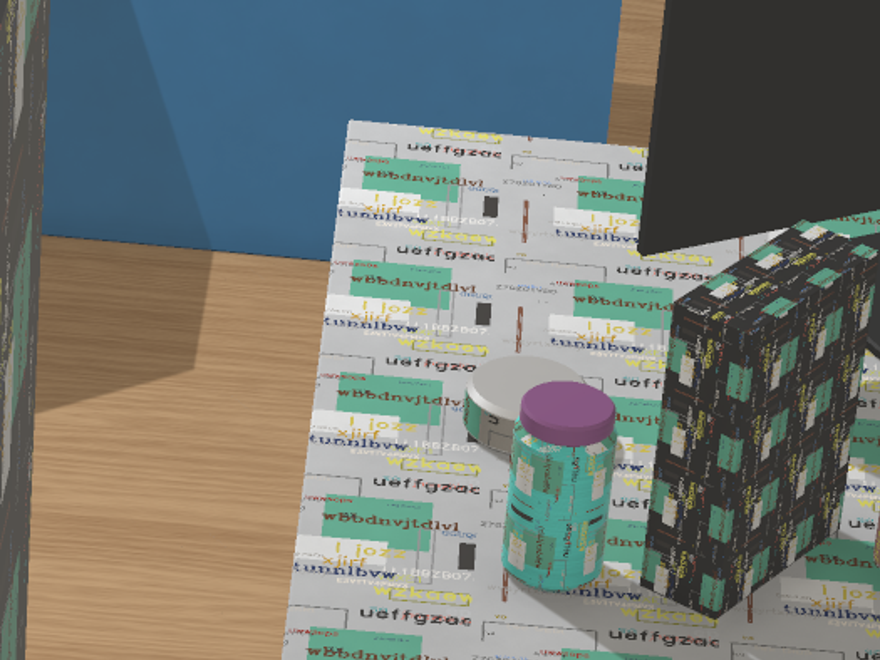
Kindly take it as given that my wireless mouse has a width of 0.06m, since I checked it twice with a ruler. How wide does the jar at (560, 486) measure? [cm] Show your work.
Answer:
Depth ~ 306.3 cm
Edges: (510, 481), (610, 491)
Apparent size = sqrt((610 - 510)**2 + (491 - 481)**2) = 100 px
Focal length ~ 4770 px
True size = depth * apparent size / focal length = 306.3 * 100 / 4770 = 6.4 cm
